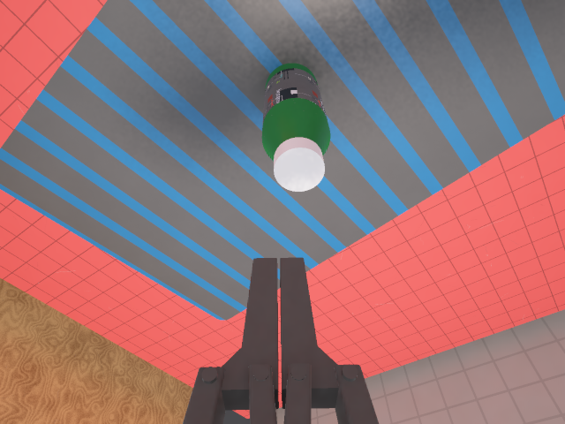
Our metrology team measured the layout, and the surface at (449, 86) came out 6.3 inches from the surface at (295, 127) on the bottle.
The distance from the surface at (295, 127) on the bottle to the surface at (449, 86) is 6.3 inches.
